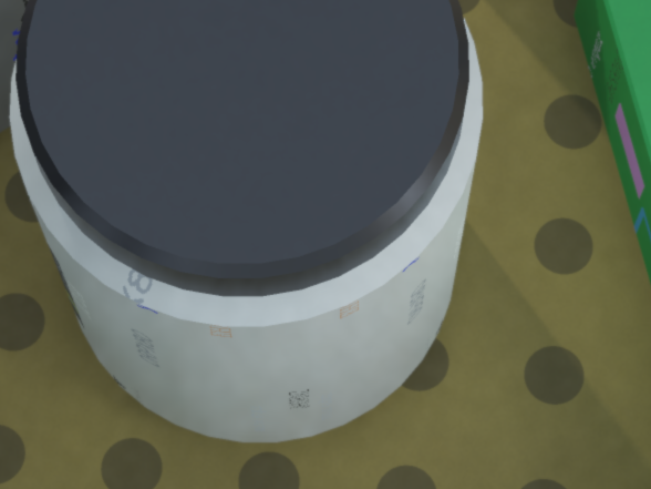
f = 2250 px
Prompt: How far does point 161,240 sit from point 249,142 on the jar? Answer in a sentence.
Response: I get 2.3 centimeters.

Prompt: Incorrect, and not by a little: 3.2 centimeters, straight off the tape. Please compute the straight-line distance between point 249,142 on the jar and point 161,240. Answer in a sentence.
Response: It's 3.2 centimeters.

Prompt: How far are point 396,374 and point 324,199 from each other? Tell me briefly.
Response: Straight line: 14.1 centimeters.

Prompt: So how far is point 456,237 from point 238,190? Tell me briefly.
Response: Straight line: 9.1 centimeters.

